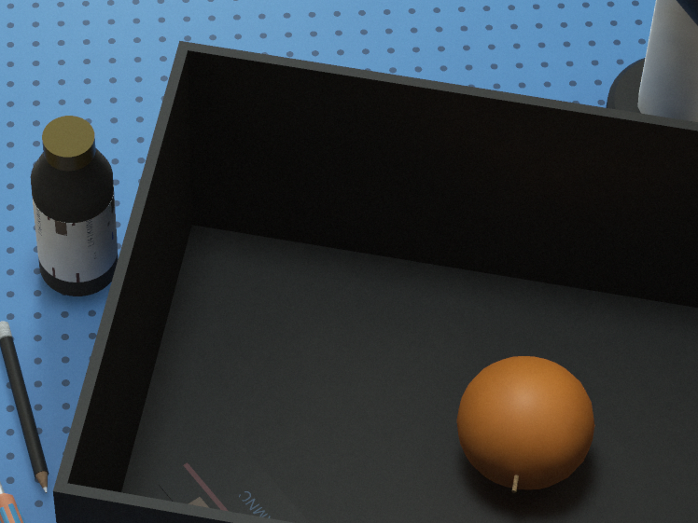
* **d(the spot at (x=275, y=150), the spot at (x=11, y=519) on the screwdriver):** 0.26 m.
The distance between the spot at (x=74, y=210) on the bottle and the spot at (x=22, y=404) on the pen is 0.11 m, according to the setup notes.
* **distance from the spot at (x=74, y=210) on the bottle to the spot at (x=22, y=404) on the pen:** 0.11 m.
